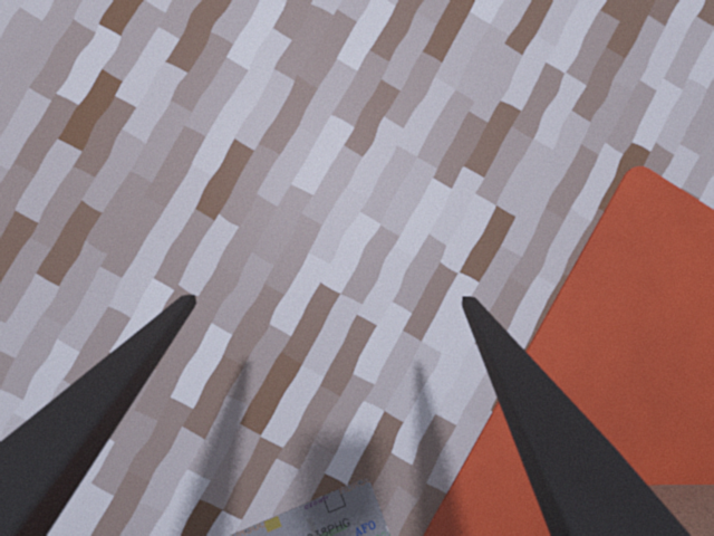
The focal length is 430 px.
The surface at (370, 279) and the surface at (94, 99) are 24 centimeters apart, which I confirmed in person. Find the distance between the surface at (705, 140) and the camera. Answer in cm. 34.1 centimeters
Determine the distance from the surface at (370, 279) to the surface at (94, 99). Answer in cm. 24 centimeters
